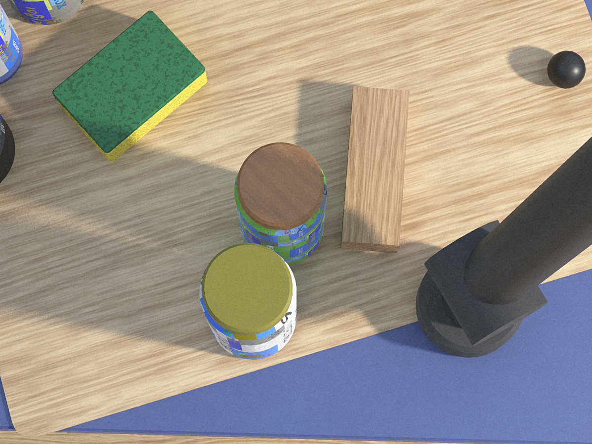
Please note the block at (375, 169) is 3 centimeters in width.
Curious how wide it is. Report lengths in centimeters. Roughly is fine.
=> 3 centimeters
